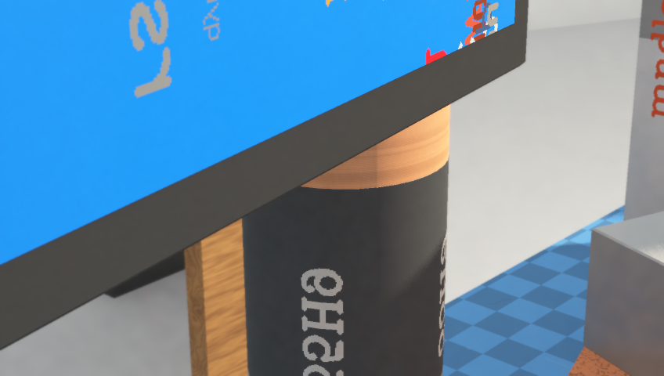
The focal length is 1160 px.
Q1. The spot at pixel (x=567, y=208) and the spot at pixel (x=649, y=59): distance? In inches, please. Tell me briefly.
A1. Approximately 83.7 in.

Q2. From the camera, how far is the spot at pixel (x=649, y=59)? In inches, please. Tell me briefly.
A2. I'd estimate 17.7 in.

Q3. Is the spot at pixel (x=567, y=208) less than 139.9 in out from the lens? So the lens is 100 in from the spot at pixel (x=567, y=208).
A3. Yes.

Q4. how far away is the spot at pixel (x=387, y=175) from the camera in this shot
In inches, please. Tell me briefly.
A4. That's 11.7 in.

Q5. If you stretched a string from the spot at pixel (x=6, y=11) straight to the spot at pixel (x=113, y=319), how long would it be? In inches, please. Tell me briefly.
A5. 77.6 in

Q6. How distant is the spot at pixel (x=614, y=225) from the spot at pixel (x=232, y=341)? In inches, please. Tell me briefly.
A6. Straight line: 48.5 in.

